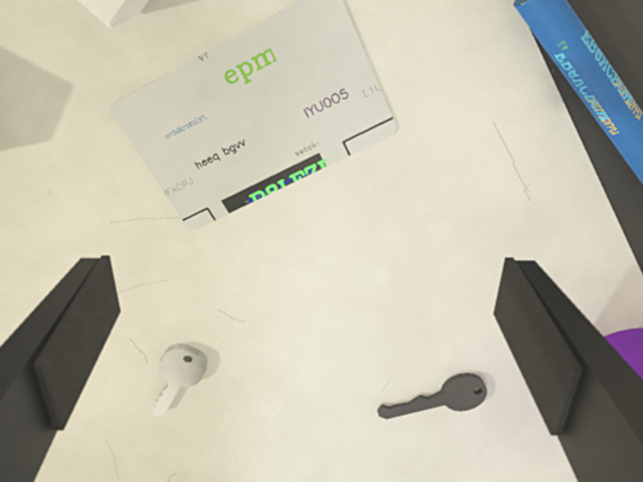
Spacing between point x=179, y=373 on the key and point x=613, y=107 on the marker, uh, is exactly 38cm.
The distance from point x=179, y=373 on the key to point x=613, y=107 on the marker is 38cm.
